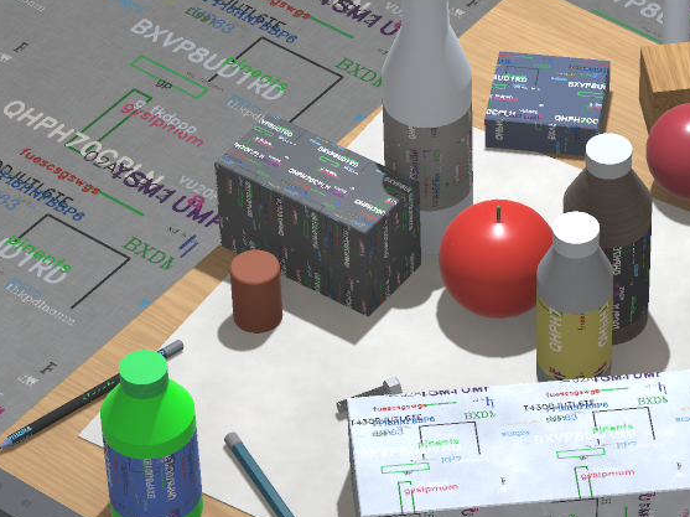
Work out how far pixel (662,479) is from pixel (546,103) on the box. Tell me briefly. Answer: 1.3 ft or so.
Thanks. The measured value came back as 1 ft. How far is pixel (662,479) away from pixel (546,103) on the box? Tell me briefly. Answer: 1 ft
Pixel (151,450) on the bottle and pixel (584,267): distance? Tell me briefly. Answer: 0.8 ft
